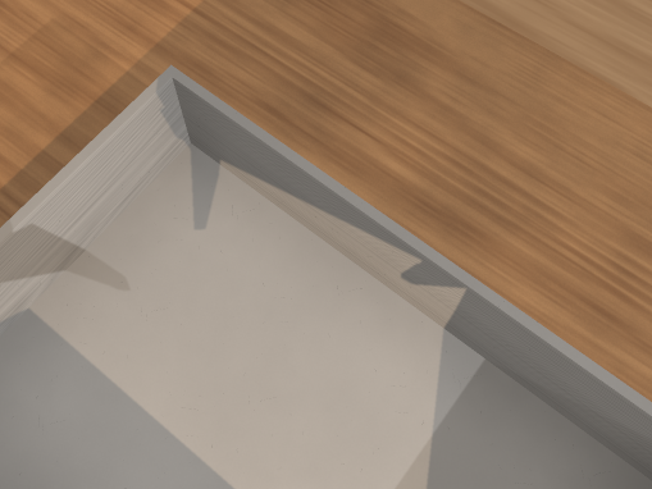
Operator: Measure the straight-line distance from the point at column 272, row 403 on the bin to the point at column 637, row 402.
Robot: 14.3 cm
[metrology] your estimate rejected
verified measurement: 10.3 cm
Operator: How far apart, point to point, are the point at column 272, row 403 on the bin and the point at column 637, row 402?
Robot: 10.3 cm
